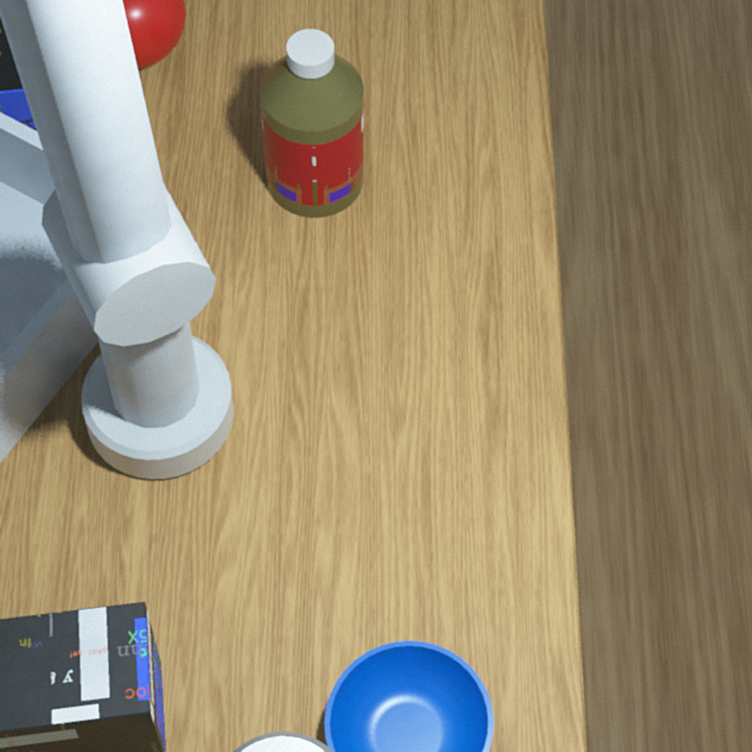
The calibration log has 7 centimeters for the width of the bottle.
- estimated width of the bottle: 7 centimeters
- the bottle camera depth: 123 centimeters
